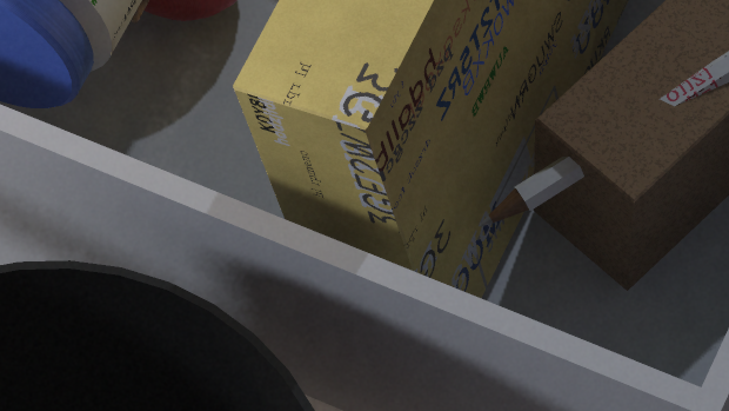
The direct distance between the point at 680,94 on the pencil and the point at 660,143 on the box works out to 0.02 meters.
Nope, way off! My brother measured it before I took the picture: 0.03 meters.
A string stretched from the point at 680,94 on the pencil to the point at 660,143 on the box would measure 0.03 meters.
